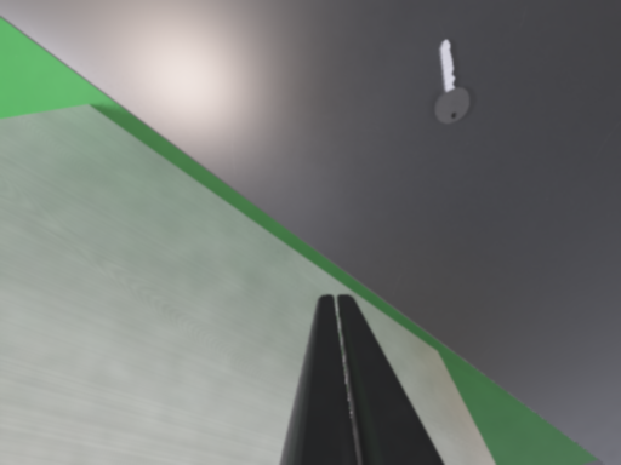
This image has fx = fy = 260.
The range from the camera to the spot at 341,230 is 230 mm.
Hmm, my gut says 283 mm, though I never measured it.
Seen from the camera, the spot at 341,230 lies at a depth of 230 mm.
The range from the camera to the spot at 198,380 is 435 mm.
